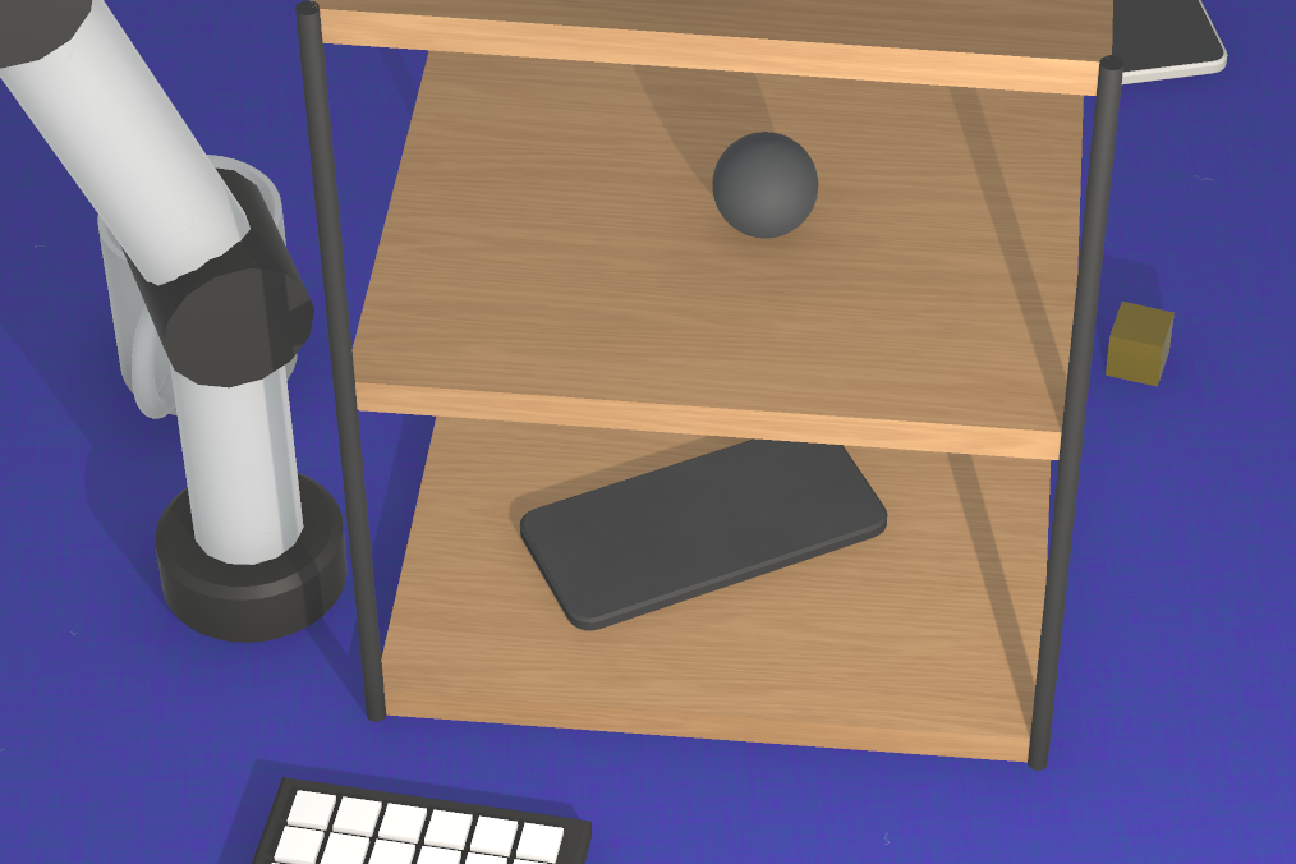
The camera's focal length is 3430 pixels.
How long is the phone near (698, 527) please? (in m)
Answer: 0.15m
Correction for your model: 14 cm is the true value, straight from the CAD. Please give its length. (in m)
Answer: 0.14m
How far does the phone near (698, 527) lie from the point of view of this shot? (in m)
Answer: 1.39m
